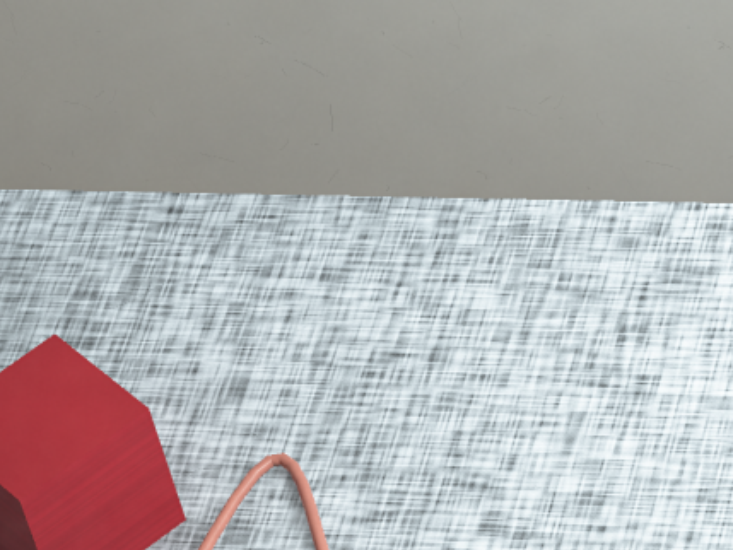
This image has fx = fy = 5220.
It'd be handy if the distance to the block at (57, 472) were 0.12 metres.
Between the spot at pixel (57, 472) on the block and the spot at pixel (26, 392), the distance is 0.03 metres.
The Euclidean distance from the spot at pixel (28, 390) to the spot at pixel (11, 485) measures 0.03 metres.
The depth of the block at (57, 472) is 1.36 metres.
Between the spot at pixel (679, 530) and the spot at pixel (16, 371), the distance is 0.18 metres.
